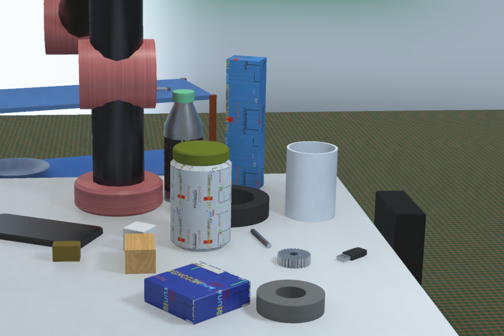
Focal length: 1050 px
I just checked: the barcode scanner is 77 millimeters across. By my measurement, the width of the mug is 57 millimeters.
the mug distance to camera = 1186 millimeters
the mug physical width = 57 millimeters
